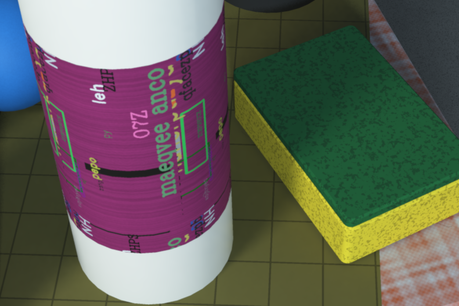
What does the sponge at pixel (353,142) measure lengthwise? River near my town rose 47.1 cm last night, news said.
11.8 cm
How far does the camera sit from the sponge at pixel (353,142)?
49.1 cm
